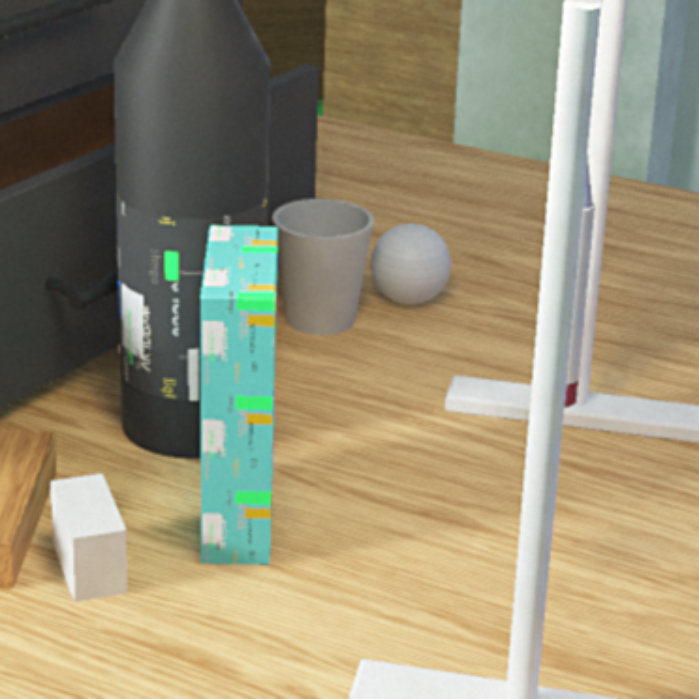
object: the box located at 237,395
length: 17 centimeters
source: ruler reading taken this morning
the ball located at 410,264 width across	5.2 centimeters.
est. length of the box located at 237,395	17 centimeters.
